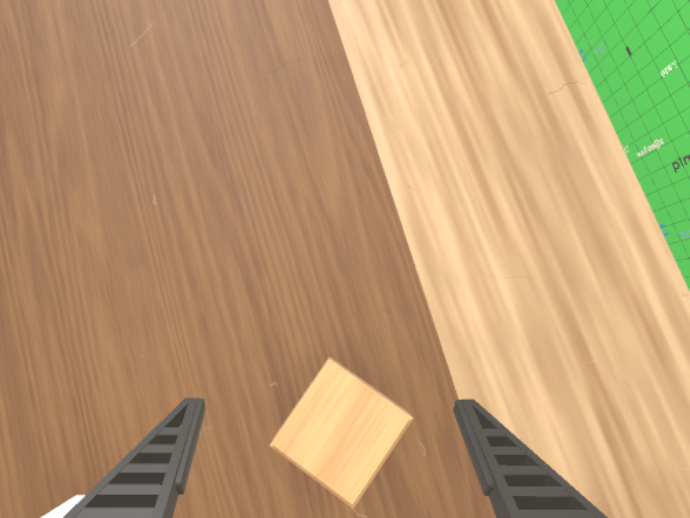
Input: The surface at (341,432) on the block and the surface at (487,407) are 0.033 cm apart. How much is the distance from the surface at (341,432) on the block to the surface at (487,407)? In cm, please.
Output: About 6.3 cm, going by the photo. Is 0.033 cm a typo?
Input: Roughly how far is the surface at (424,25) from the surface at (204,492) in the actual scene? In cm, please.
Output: 22.4 cm
